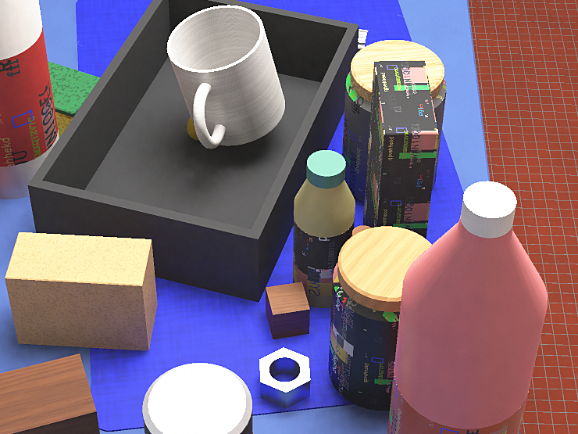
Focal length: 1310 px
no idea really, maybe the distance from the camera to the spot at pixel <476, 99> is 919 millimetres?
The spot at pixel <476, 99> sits 1285 millimetres from the camera.
